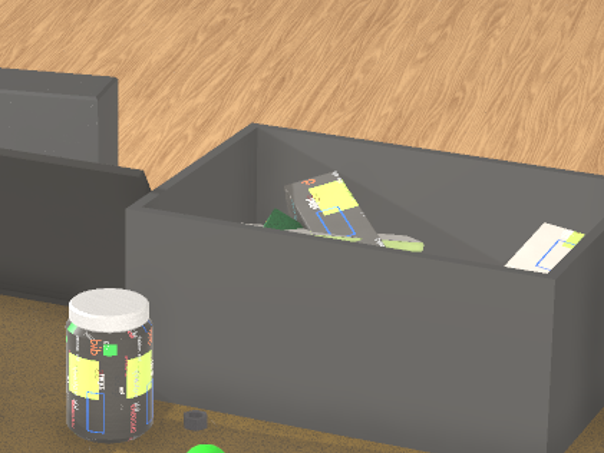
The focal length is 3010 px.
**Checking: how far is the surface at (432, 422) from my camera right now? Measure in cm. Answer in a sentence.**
The scene depth at the surface at (432, 422) is 248 centimeters.

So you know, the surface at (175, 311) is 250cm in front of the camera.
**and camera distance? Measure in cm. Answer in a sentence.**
The camera is separated from the surface at (175, 311) by 250 centimeters.

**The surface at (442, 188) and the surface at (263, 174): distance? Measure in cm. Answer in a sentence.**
A straight line from the surface at (442, 188) to the surface at (263, 174) would be 17 centimeters long.

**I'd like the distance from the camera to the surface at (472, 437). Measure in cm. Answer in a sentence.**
Along the camera's viewing axis, the surface at (472, 437) is 243 centimeters out.

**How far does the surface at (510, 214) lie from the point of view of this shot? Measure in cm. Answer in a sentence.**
The distance from the camera to the surface at (510, 214) is 262 centimeters.

